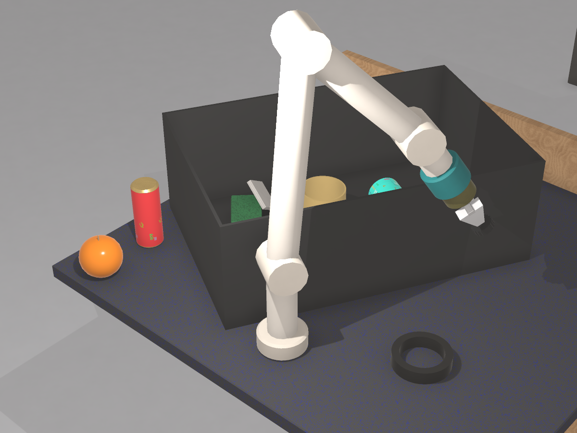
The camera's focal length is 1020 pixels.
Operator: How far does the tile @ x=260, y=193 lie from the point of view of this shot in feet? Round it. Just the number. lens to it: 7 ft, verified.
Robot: 7
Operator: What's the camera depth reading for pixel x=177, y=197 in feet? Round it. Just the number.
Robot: 7
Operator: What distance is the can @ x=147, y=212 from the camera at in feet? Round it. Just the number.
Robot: 7
